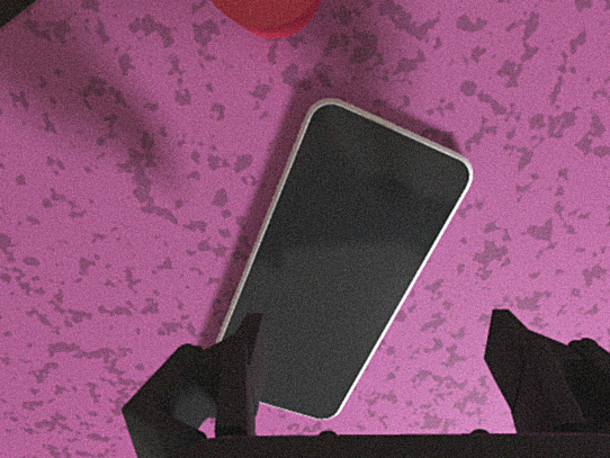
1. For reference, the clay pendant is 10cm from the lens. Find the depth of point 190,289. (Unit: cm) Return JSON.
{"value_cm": 19.3}
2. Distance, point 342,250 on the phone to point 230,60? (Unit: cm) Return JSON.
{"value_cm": 9.1}
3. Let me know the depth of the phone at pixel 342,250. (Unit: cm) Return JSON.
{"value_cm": 17.5}
